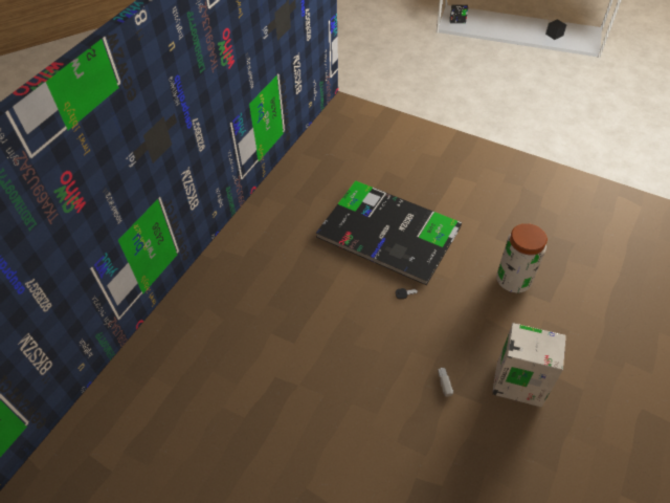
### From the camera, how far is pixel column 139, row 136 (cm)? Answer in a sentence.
Measured from the camera, pixel column 139, row 136 is 94.1 cm away.

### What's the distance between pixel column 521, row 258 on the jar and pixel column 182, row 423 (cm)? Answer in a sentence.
As the crow flies, pixel column 521, row 258 on the jar to pixel column 182, row 423 is 62.5 cm.

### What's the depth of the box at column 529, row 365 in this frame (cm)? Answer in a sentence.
Measured from the camera, the box at column 529, row 365 is 92.9 cm away.

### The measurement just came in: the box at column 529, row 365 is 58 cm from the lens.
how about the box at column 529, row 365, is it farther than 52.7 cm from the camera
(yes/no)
Yes

